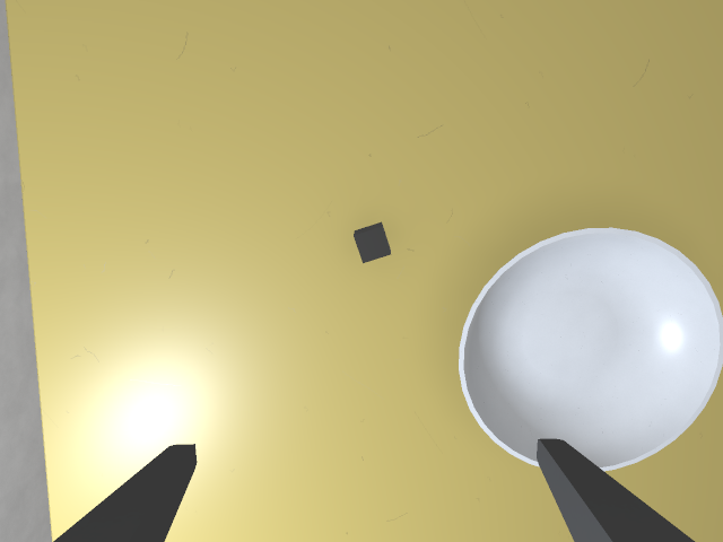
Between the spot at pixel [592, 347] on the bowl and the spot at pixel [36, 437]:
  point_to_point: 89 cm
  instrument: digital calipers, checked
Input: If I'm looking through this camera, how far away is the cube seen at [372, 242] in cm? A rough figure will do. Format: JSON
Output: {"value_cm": 34}
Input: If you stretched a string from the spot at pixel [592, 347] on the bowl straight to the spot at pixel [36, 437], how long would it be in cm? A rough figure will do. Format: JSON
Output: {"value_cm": 89}
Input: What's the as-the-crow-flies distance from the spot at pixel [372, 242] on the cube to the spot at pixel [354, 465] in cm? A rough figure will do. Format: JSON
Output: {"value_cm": 17}
